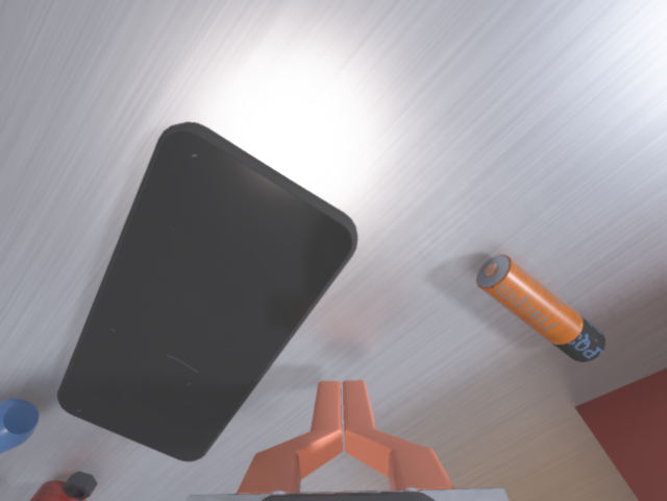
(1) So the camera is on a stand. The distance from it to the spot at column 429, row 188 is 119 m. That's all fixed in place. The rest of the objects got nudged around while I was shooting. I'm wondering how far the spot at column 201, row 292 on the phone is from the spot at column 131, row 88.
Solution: 70mm
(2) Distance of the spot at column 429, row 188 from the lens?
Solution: About 119mm, going by the photo. Is 119 m a typo?
